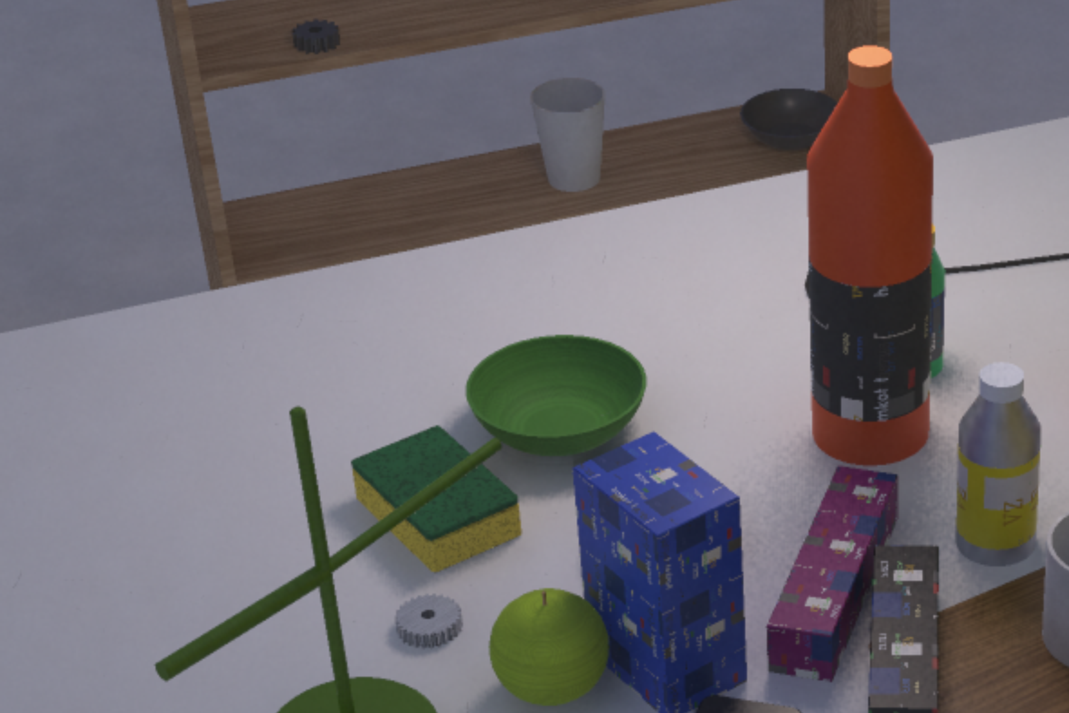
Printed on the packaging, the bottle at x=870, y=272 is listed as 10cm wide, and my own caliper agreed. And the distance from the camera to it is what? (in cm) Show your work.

Physical span = 10.0 cm (from the question)
Edge pixels: (809, 255), (930, 255)
Span in the image = 930 − 809 = 121 px
Focal length ≈ 2590 px
Distance from the camera = focal length × physical span / span in the image = 2590 × 10.0 / 121 = 214.0 cm
